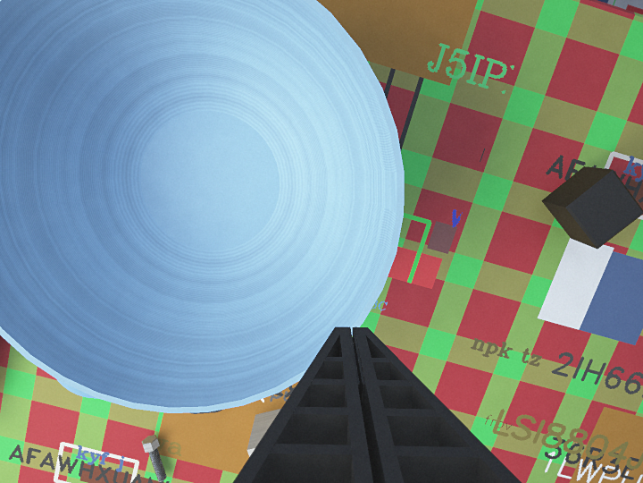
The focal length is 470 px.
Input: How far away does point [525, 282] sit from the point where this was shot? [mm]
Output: Around 288 mm.
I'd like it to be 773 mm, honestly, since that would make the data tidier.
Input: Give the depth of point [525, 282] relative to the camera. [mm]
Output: Looks like 288 mm.
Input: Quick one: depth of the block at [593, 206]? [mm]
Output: Its depth is about 247 mm.
